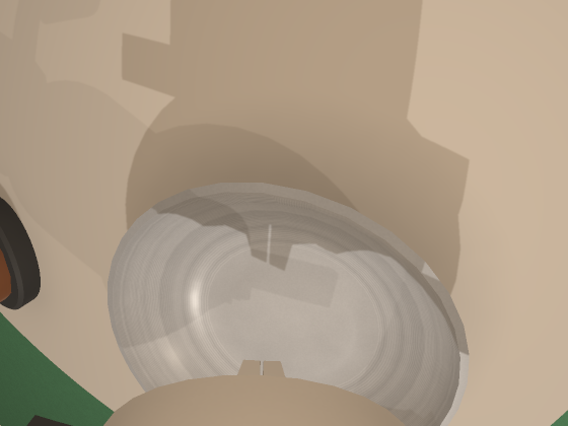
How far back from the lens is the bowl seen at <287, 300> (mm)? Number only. 152
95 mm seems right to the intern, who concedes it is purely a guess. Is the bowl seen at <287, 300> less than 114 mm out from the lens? no
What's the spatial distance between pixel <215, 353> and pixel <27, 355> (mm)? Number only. 2257
